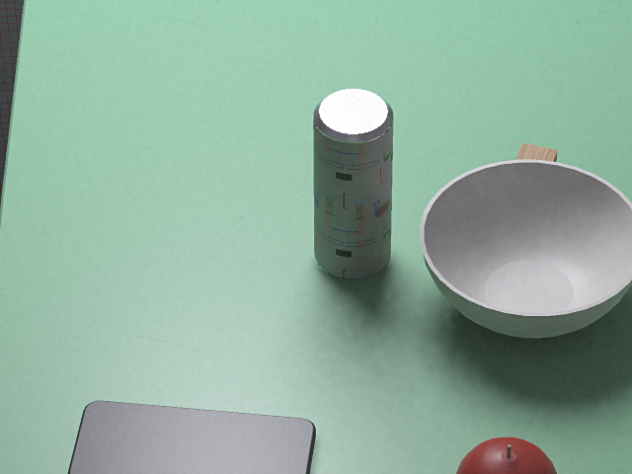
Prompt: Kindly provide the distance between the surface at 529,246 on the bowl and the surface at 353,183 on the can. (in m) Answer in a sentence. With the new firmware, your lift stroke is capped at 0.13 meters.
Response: I'd say 0.15 meters.

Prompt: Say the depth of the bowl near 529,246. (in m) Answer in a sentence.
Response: I'd say 1.86 meters.

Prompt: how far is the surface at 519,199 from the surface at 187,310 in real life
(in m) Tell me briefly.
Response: Straight line: 0.24 meters.

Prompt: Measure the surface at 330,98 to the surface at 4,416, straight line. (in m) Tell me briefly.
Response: approx 0.3 meters

